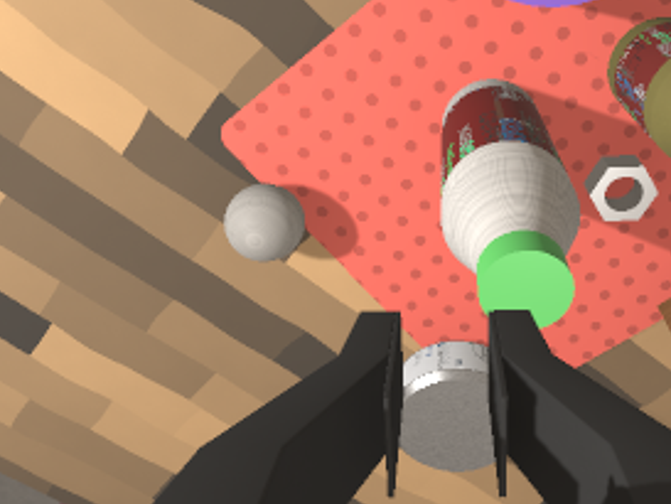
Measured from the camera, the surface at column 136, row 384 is 458 mm away.
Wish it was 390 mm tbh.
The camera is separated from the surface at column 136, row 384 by 458 mm.
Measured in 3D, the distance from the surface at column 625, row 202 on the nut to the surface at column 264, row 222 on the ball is 197 mm.
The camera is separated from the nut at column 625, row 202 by 325 mm.
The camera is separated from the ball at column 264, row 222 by 330 mm.
